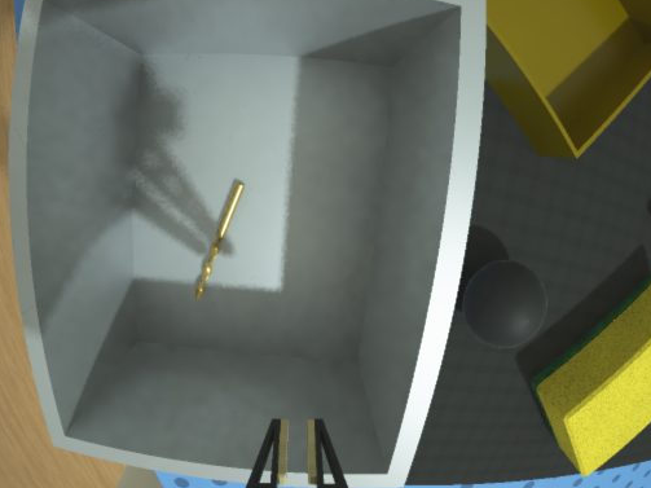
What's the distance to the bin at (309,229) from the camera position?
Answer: The bin at (309,229) sits 0.169 m from the camera.
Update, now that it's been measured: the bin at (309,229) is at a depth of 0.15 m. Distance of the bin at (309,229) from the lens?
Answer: The depth at the bin at (309,229) is 0.15 m.
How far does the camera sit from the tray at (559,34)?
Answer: Along the camera's viewing axis, the tray at (559,34) is 0.137 m out.
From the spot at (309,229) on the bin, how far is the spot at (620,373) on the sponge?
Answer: The 3D distance between the spot at (309,229) on the bin and the spot at (620,373) on the sponge comes to 0.157 m.
